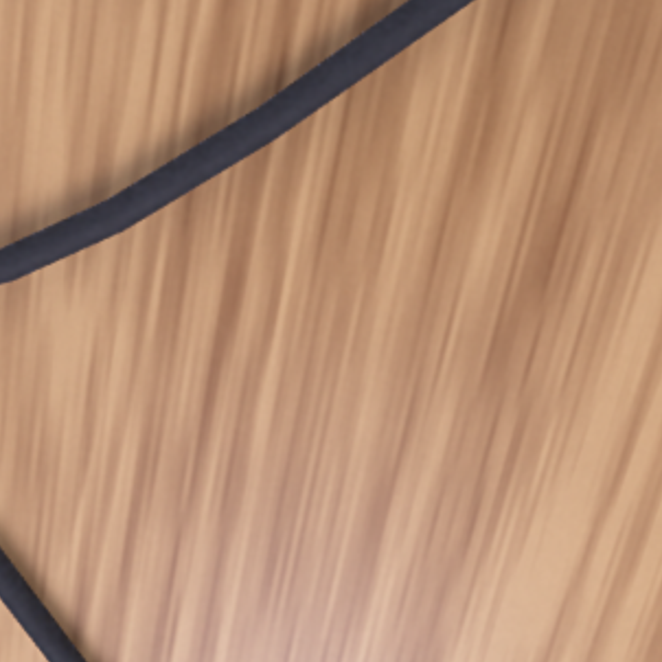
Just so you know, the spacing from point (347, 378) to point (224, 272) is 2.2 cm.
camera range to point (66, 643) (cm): 14.8
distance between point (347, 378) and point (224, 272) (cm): 2.2
